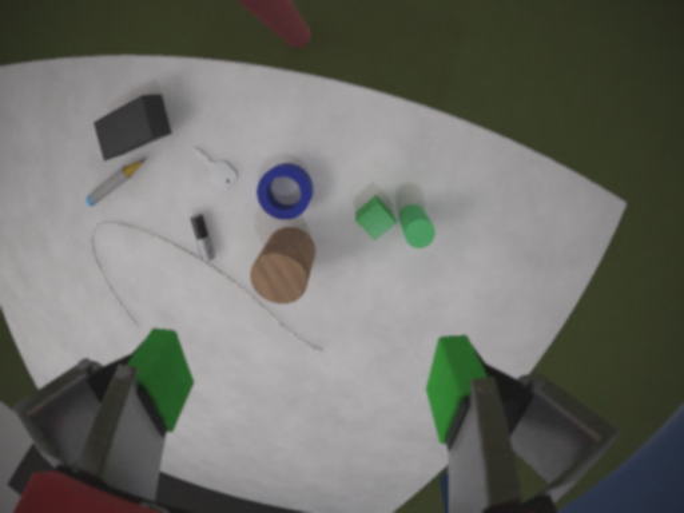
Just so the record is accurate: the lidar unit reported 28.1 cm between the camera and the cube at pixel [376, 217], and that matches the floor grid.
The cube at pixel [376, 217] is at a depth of 28.1 cm.
